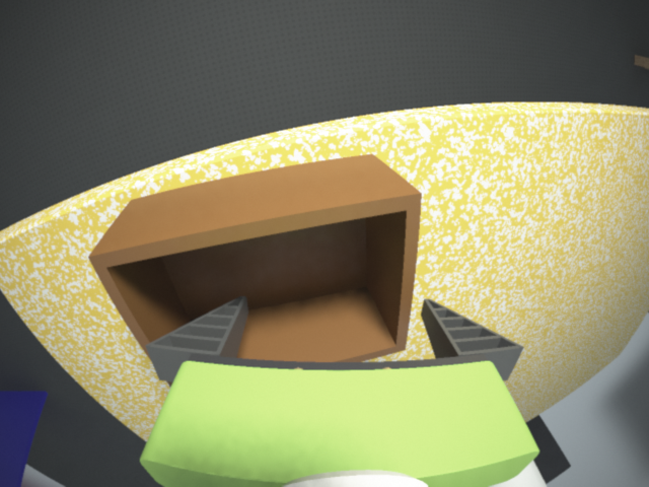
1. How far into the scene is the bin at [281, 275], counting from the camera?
around 0.191 m
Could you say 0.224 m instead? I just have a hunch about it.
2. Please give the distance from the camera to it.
around 0.191 m
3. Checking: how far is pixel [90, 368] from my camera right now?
around 0.207 m
